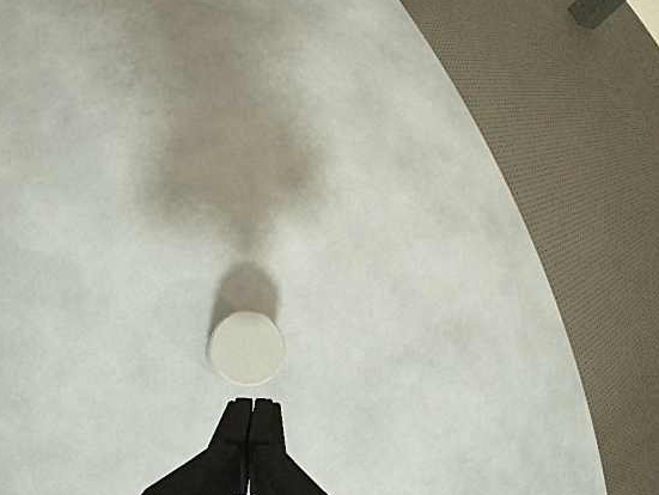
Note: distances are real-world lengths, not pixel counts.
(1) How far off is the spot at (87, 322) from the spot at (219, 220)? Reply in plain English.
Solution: My estimate is 0.1 metres.
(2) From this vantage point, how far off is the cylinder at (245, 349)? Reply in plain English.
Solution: Approximately 0.2 metres.
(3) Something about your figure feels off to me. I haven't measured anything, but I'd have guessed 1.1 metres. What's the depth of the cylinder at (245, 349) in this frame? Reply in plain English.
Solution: 0.2 metres, roughly.
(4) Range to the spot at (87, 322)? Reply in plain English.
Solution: About 0.21 metres from the camera.
